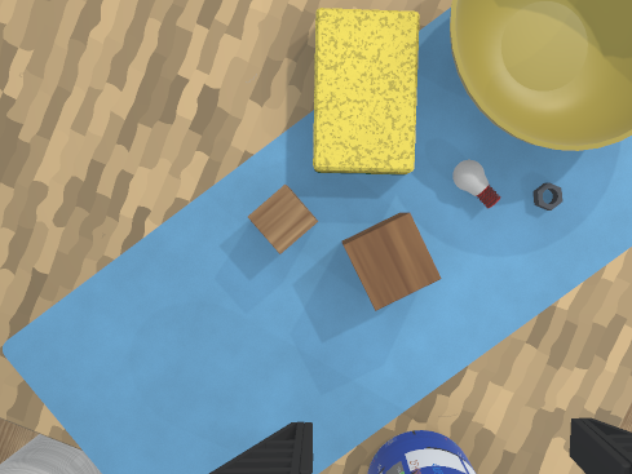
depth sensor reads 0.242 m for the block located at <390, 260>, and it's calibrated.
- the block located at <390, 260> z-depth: 0.242 m
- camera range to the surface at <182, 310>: 0.281 m
